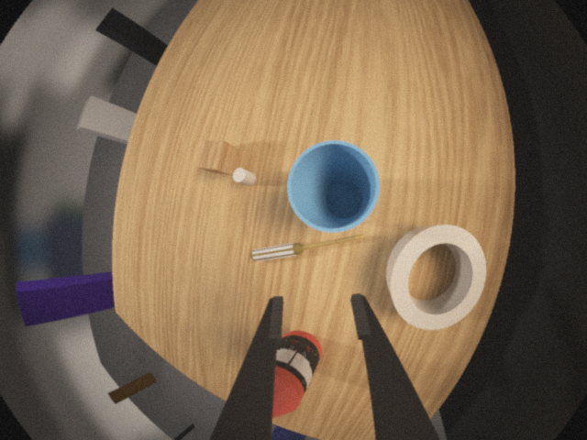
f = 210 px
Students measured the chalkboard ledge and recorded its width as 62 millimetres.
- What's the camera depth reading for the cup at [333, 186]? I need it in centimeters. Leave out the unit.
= 25.6
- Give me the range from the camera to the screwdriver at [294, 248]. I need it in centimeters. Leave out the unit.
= 25.8
